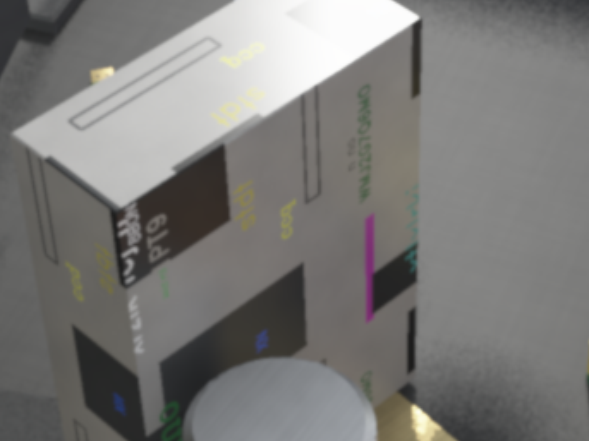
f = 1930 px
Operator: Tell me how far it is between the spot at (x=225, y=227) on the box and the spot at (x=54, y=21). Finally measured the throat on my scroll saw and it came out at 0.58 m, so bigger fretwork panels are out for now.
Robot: 0.391 m.
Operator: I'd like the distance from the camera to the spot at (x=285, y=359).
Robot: 0.757 m.
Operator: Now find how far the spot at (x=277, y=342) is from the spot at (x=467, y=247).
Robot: 0.194 m.
